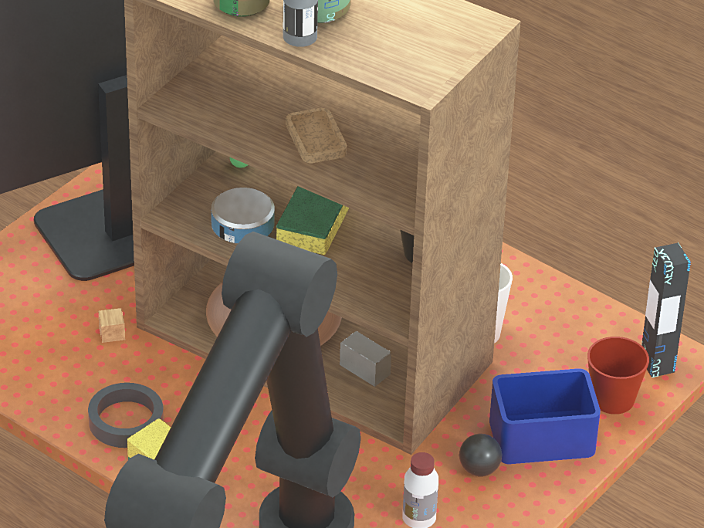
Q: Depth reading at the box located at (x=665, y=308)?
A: 363 cm
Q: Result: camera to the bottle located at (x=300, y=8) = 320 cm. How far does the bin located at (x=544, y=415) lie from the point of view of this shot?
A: 358 cm
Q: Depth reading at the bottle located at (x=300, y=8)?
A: 320 cm
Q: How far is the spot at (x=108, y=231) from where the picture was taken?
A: 382 cm
